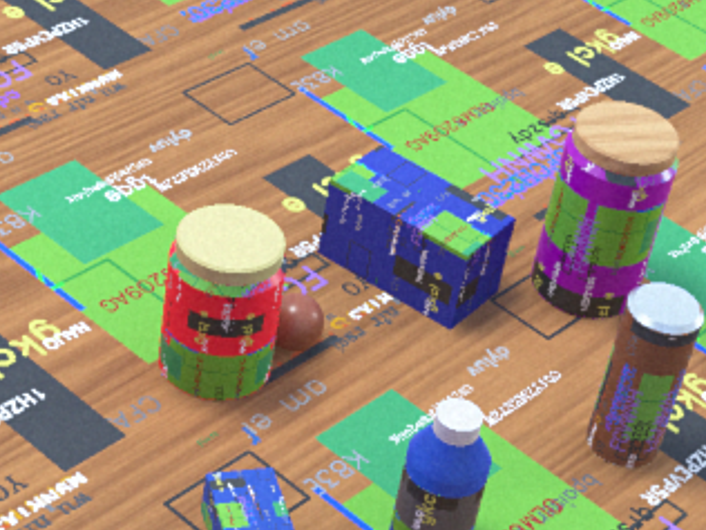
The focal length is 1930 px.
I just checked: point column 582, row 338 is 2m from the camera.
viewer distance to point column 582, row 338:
2m
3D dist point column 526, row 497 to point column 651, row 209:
0.3m
